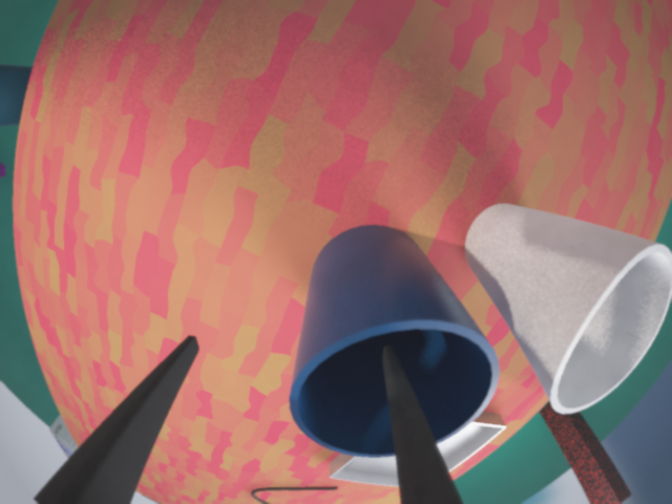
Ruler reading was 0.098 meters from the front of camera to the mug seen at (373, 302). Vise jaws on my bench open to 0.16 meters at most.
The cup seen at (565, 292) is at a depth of 0.083 meters.
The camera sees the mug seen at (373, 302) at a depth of 0.098 meters.
